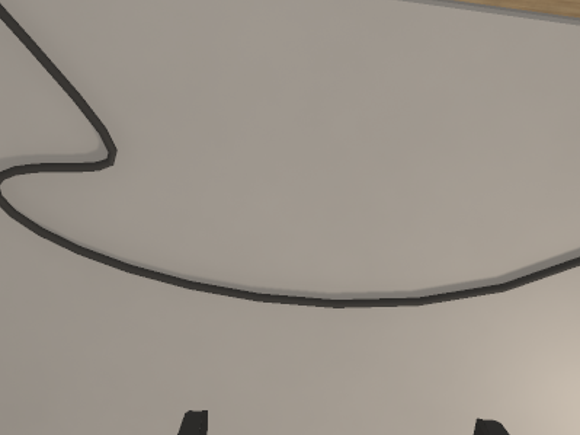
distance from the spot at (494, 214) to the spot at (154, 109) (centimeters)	18.7
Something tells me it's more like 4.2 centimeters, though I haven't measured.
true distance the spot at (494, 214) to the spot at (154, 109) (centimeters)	18.7
